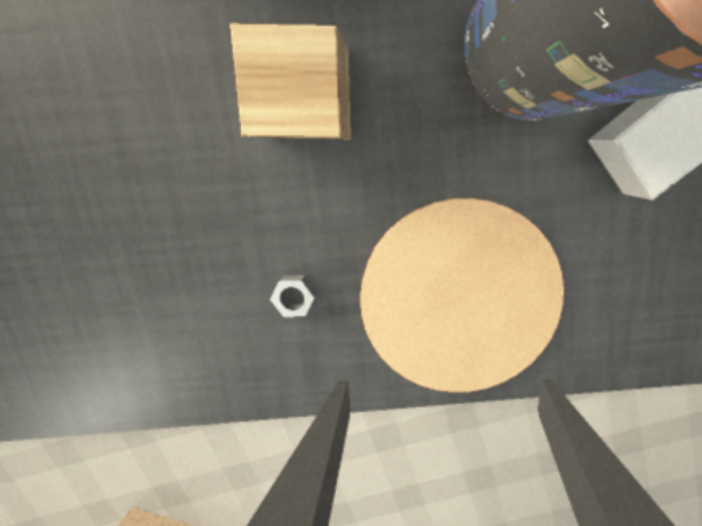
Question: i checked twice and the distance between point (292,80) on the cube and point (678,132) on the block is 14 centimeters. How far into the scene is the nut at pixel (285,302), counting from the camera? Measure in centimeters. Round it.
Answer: 22

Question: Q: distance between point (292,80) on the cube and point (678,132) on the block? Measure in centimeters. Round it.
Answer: 14

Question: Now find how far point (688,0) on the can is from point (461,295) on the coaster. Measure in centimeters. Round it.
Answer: 16

